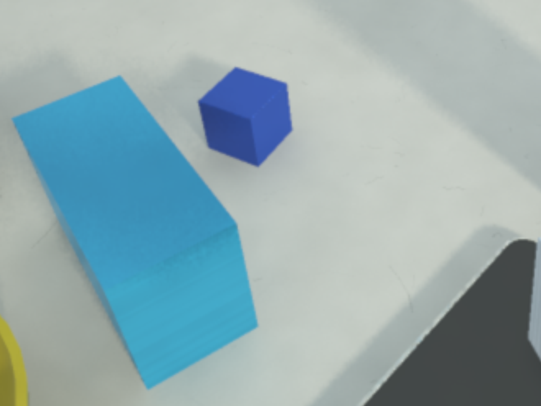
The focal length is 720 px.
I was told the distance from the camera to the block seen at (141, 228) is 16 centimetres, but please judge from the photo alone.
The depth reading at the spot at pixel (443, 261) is 26 centimetres.
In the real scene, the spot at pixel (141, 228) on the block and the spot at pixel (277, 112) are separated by 11 centimetres, point to point.
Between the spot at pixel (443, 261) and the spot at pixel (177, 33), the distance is 20 centimetres.
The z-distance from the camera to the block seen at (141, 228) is 22 centimetres.
